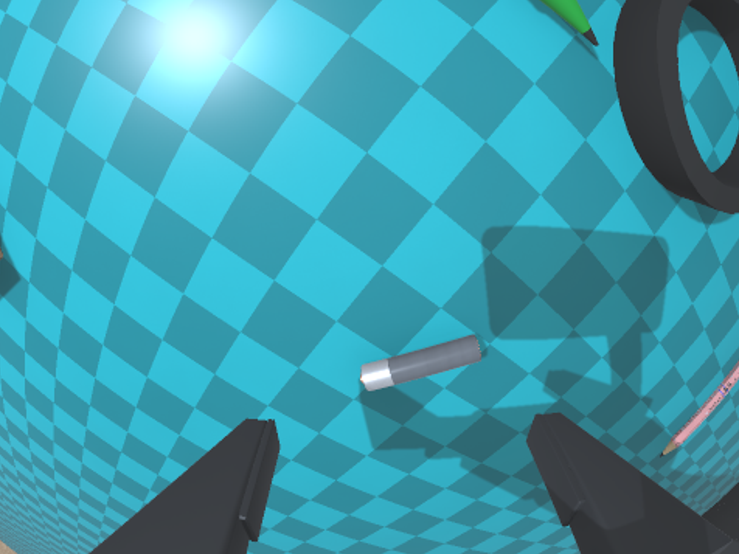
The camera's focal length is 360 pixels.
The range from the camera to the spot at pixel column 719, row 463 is 199 mm.
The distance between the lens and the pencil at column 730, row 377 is 146 mm.
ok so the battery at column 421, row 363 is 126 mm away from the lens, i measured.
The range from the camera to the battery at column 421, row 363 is 126 mm.
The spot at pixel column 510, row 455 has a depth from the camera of 162 mm.
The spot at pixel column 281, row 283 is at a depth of 124 mm.
